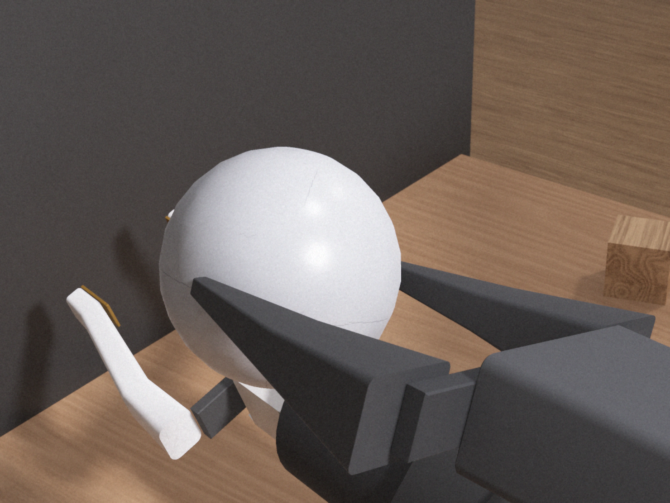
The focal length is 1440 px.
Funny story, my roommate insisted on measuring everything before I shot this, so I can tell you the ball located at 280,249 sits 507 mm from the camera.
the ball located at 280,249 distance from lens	507 mm
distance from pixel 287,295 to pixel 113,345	450 mm
